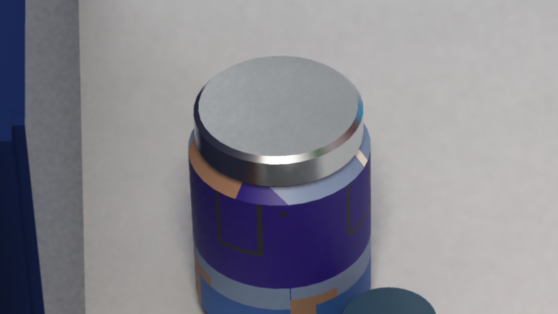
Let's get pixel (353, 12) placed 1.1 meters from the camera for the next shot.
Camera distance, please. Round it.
The distance from the camera to pixel (353, 12) is 1.27 meters.
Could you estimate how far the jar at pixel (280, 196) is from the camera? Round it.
Measured from the camera, the jar at pixel (280, 196) is 1.05 meters away.
